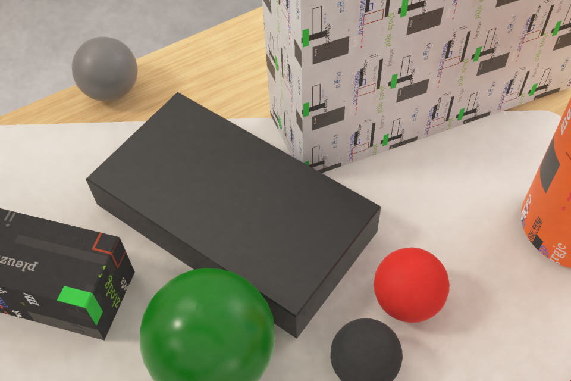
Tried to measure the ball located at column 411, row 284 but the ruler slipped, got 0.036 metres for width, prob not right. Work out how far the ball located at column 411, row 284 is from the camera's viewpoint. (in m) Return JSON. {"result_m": 0.359}
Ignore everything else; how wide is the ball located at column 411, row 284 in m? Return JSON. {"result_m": 0.039}
